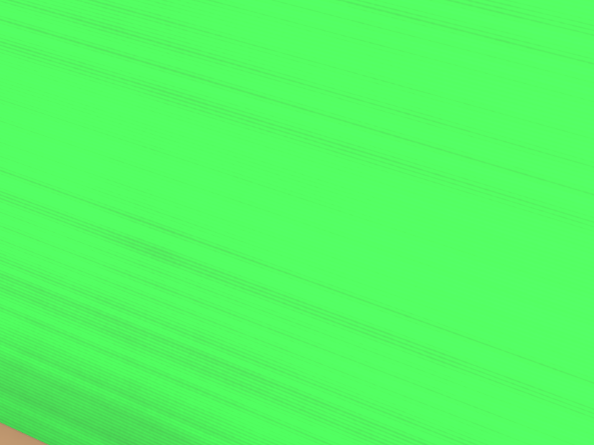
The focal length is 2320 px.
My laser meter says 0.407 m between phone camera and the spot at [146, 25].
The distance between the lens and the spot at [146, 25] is 0.407 m.
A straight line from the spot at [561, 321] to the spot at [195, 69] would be 0.083 m long.
